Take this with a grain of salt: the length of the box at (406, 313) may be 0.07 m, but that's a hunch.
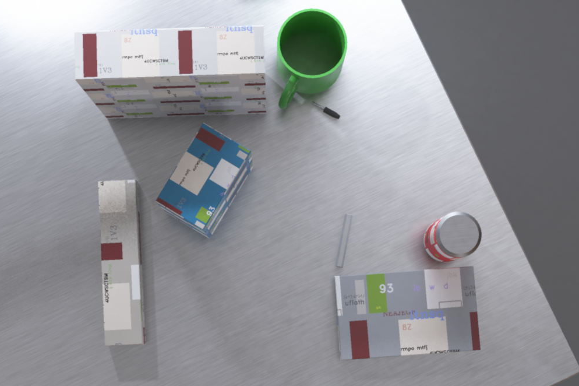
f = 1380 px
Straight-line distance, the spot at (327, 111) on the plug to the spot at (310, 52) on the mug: 0.08 m.
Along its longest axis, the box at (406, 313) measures 0.17 m.
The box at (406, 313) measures 0.1 m across.
